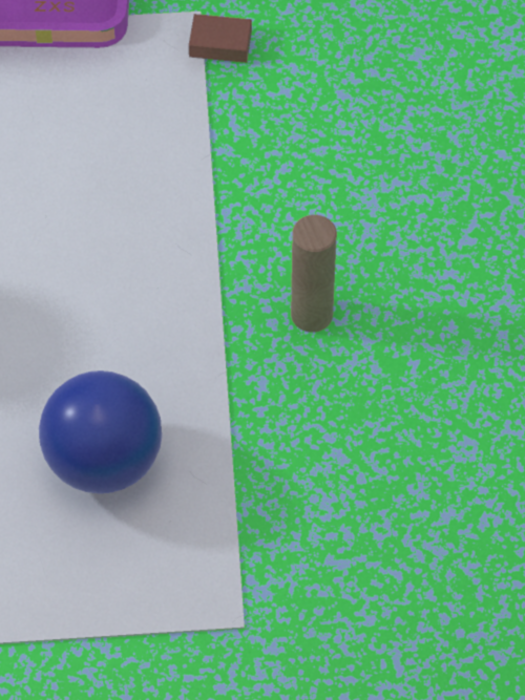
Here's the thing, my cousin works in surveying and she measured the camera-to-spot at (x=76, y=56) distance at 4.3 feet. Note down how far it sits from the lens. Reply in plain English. I'll go with the given 4.3 feet.
